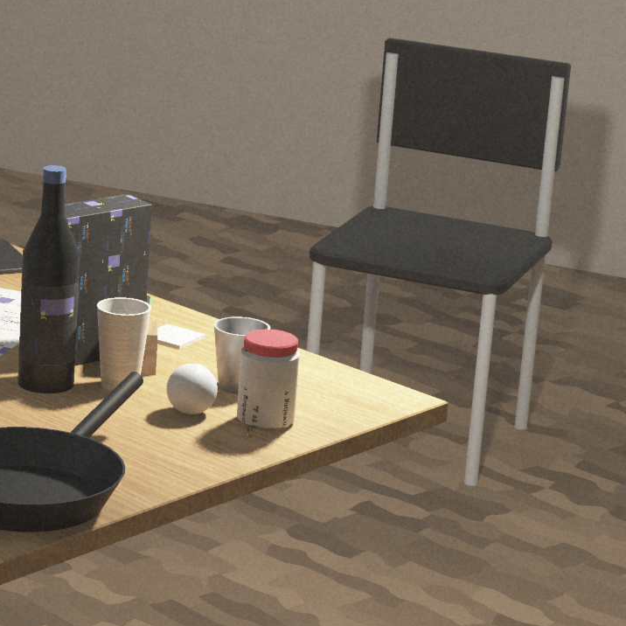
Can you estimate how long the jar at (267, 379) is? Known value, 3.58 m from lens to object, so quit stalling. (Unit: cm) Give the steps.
Distance = 358.0 cm (from the question)
Endpoints: (264, 429), (272, 330)
Span in pixels = √((272 − 264)² + (429 − 330)²) = 99 px
Focal length ≈ 2440 px
Actual span = distance × span in pixels / focal length = 358.0 × 99 / 2440 = 14.5 cm
